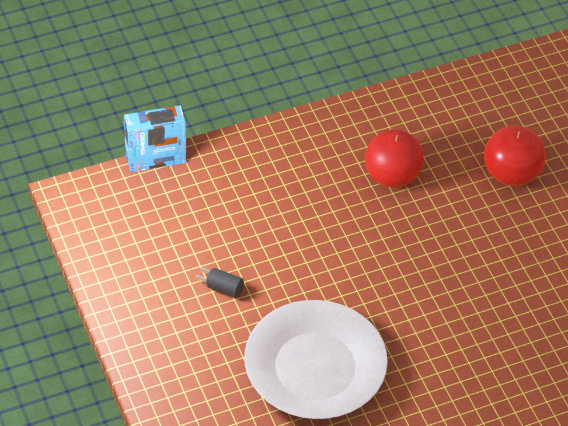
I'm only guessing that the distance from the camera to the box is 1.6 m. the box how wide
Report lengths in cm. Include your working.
Distance ≈ 251.8 cm
Edge pixels: (125, 143), (185, 133)
Span in pixels = √((185 - 125)² + (143 - 133)²) = 61 px
Focal length ≈ 2010 px
Real span = distance · span in pixels / focal length = 251.8 · 61 / 2010 = 7.6 cm
